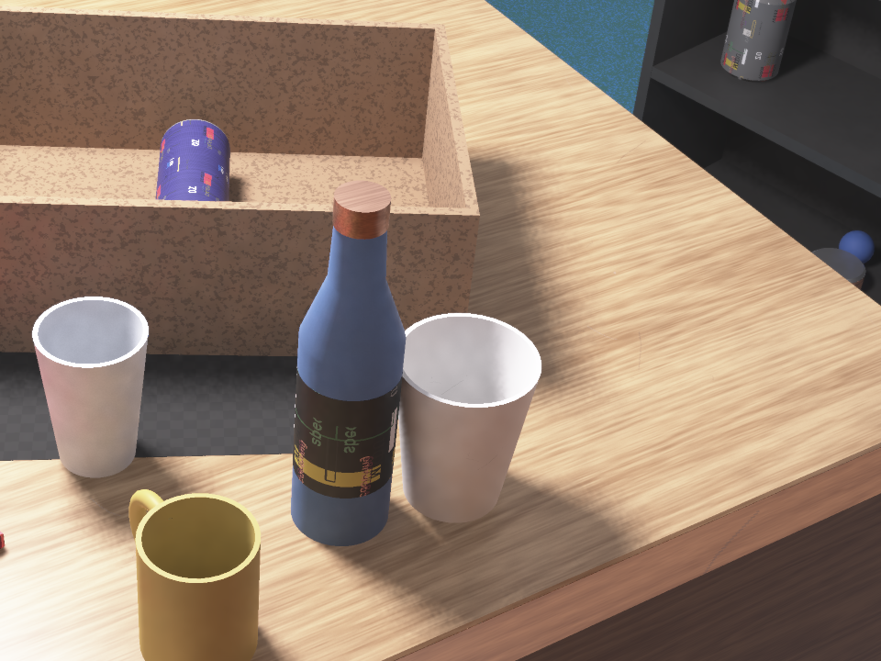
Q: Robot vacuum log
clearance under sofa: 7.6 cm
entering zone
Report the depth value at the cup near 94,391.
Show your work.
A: True span ≈ 11.0 cm
Edges: (82, 297), (121, 470)
Span in the image = √((121 - 82)² + (470 - 297)²) = 177 px
Focal length ≈ 1590 px
Distance = focal length × true span / span in the image = 1590 × 11.0 / 177 = 98.8 cm
